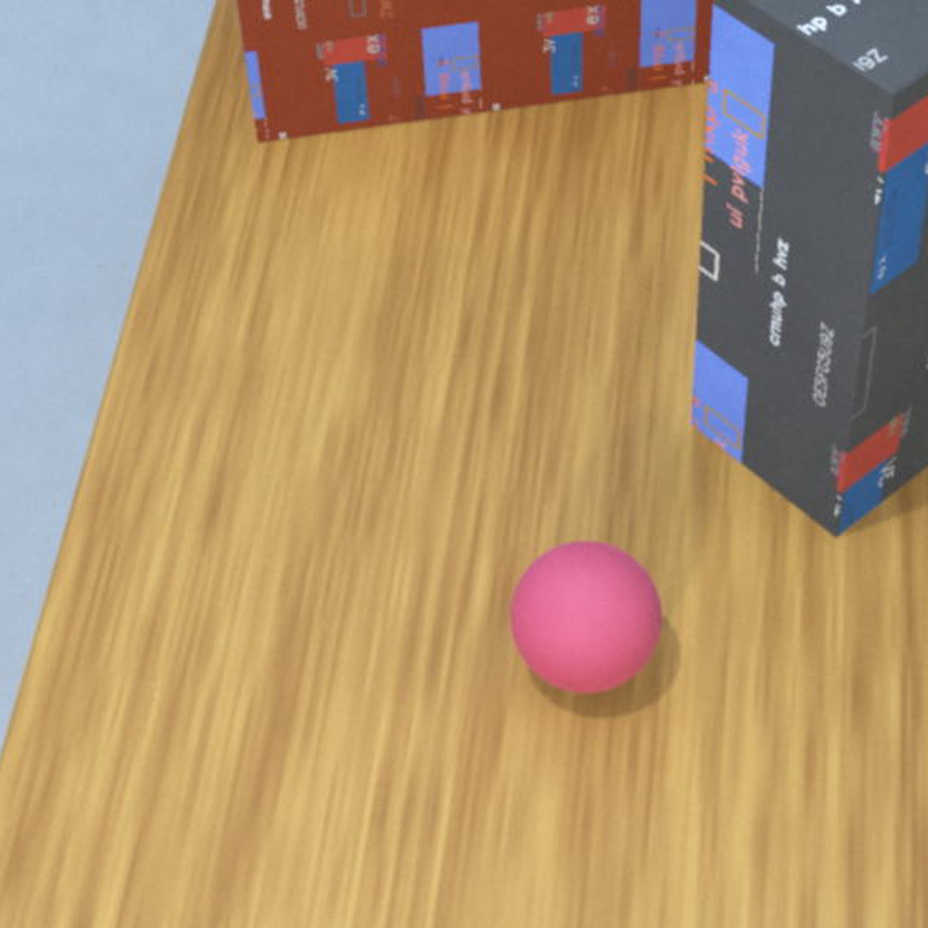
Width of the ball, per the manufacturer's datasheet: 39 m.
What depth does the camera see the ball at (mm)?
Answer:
Depth: 614 millimetres.
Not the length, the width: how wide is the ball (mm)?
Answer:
I think there's been a mix-up: it looks like 39 millimetres, not 39 m.
